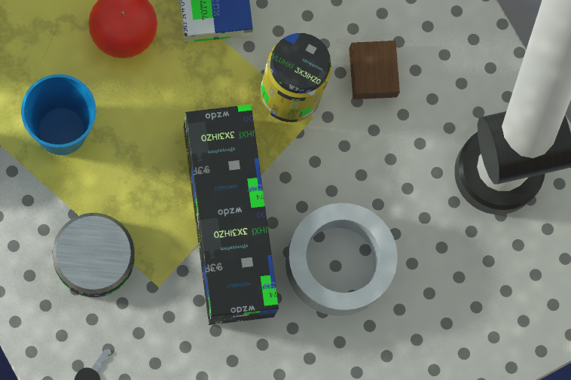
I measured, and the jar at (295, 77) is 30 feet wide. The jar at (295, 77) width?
That 30 feet doesn't fit this picture. I'd estimate 0.2 feet.
